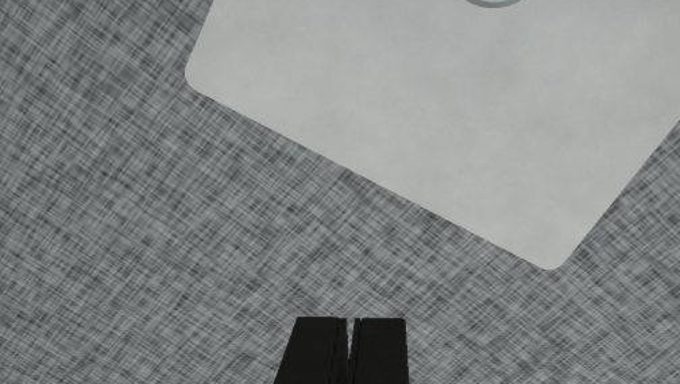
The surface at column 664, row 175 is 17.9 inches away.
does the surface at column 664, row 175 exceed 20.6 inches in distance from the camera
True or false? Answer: false
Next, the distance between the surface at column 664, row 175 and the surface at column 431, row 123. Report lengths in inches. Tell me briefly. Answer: I get 5.9 inches.
